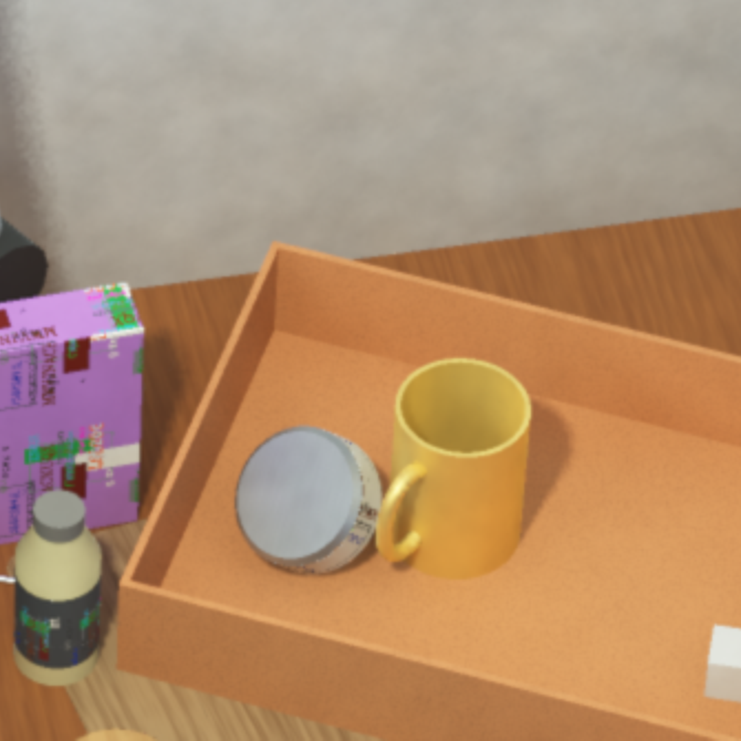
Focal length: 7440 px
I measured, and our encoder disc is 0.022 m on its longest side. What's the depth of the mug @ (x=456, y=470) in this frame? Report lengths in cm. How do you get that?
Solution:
Actual span ≈ 13.0 cm
Endpoints: (440, 575), (475, 361)
Span in the image = √((475 − 440)² + (575 − 361)²) = 217 px
Depth = focal length × actual span ÷ span in the image = 7440 × 13.0 ÷ 217 = 445.7 cm
